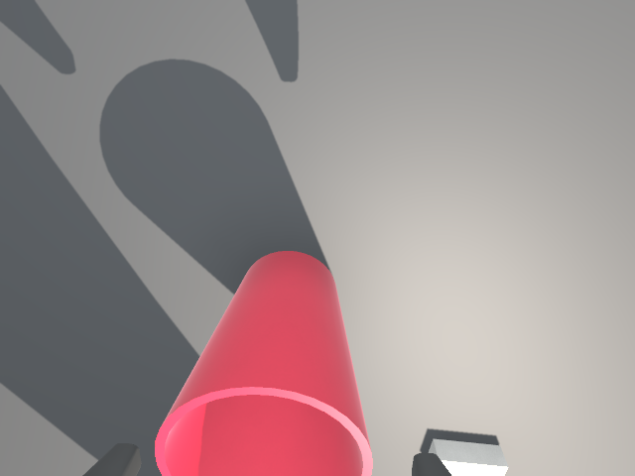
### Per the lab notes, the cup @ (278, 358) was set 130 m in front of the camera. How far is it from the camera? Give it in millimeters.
It looks closer to 130 mm, so I'd double-check that 130 m.

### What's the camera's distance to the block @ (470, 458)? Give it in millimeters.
I'd estimate 257 mm.

